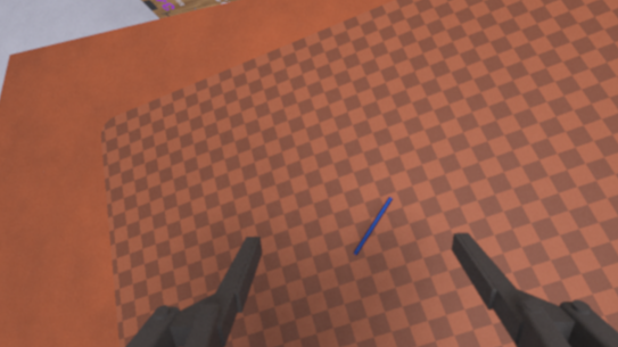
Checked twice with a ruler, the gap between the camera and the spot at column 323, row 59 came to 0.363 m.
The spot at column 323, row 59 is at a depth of 0.363 m.
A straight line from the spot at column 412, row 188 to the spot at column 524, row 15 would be 0.238 m long.
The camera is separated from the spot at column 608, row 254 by 0.247 m.
